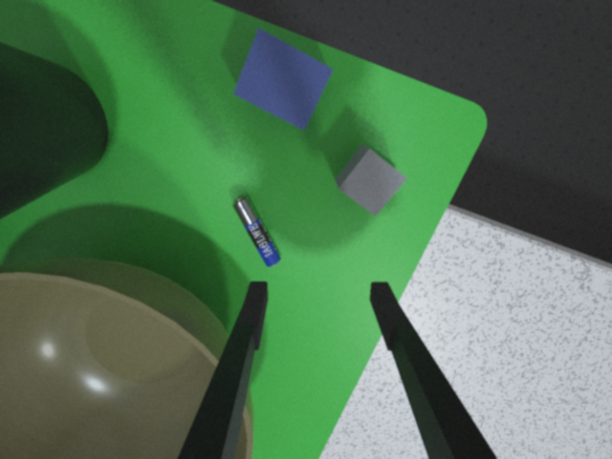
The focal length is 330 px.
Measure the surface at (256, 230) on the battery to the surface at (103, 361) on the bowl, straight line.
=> 0.154 metres
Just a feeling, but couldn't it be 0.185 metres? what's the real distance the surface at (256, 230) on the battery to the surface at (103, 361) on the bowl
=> 0.154 metres
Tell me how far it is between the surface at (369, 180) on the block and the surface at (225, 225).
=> 0.092 metres
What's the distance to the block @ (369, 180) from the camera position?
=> 0.167 metres
